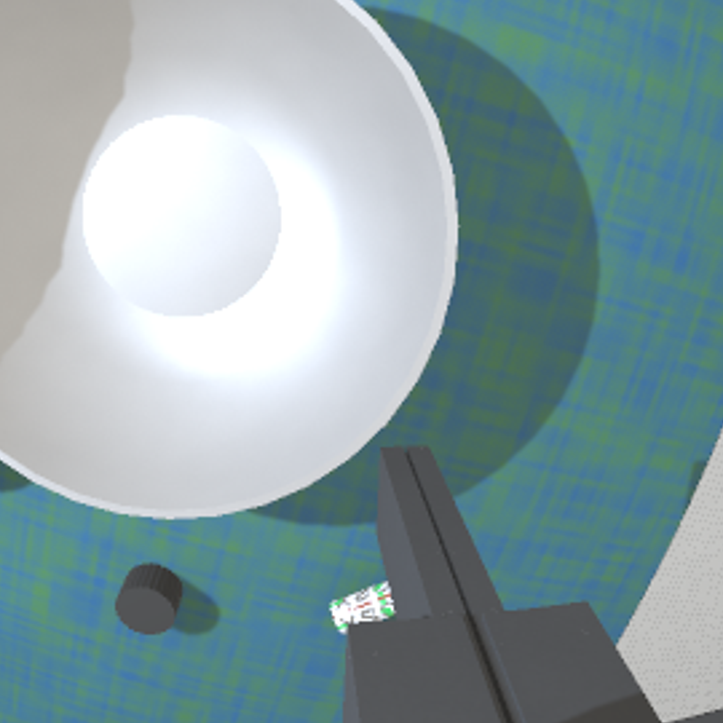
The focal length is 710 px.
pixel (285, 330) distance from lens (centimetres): 23.6
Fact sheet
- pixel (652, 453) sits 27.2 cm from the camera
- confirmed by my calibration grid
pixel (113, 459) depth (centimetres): 21.6
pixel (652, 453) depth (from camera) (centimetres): 27.2
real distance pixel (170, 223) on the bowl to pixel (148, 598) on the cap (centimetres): 14.4
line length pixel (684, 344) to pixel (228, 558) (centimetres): 19.7
